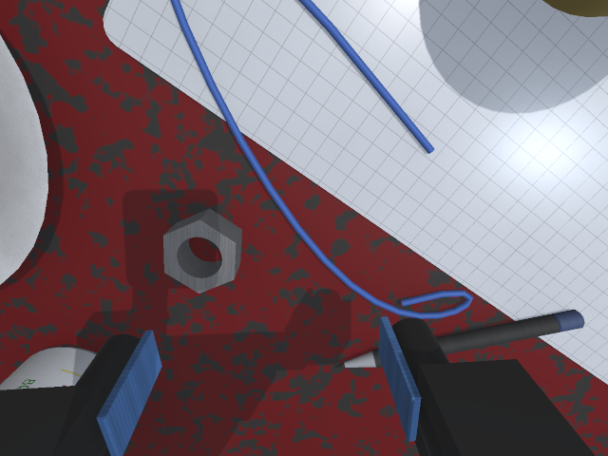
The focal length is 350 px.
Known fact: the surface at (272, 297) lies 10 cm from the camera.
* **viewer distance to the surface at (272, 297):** 10 cm
